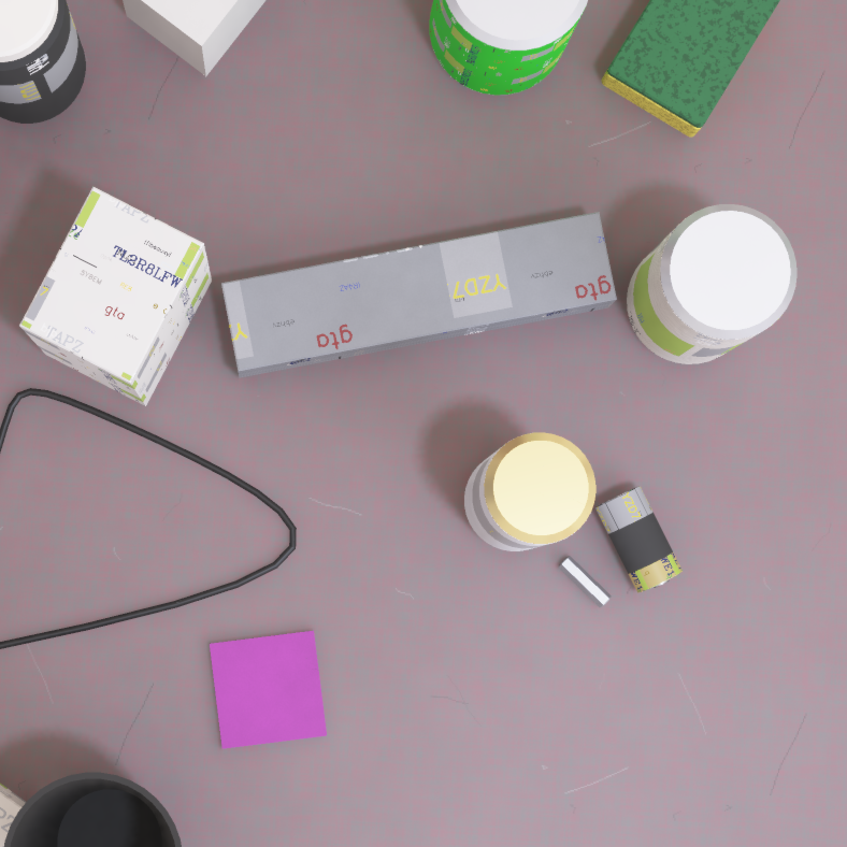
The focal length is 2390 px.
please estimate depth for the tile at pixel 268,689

124.8 centimeters

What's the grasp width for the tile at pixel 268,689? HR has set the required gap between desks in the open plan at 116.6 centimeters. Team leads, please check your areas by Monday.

5.4 centimeters

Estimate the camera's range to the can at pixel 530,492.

112.6 centimeters

